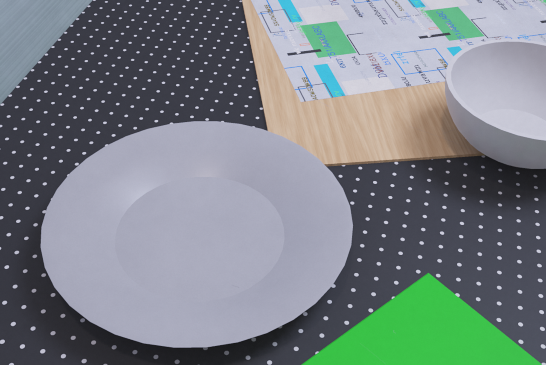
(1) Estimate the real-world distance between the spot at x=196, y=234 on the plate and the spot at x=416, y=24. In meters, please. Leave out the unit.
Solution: 0.275
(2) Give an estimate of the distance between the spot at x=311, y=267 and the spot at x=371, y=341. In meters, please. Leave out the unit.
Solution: 0.053
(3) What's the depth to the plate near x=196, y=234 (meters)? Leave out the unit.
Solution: 0.374
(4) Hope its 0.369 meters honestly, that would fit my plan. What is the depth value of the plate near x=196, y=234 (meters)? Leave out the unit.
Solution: 0.374
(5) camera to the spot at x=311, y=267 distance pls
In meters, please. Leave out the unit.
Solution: 0.348
